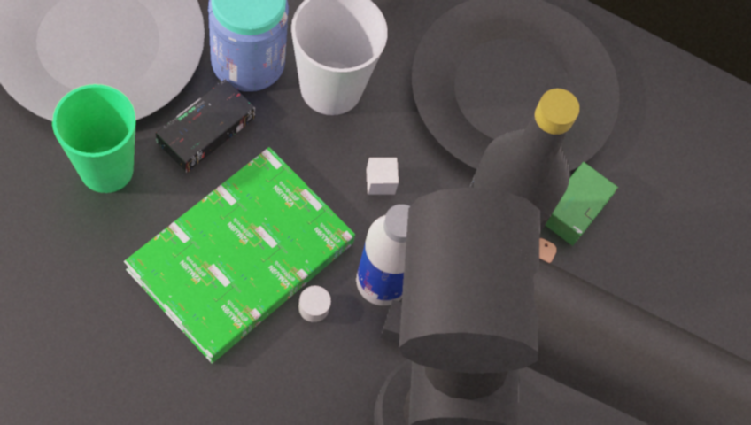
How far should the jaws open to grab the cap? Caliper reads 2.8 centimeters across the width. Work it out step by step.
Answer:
True size ≈ 2.8 cm, as given
There's nothing to calculate: the width is 2.8 cm.
